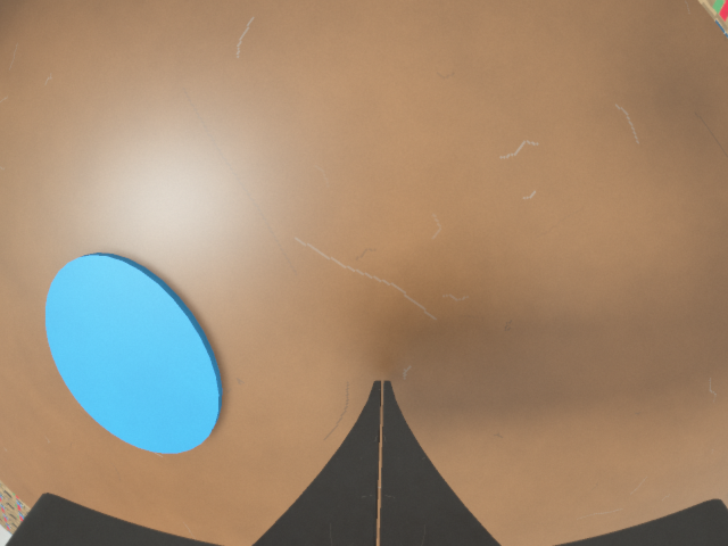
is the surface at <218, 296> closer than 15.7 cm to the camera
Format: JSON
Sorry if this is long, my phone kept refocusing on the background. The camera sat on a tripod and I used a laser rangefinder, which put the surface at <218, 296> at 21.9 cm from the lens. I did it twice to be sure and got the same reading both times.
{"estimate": false}

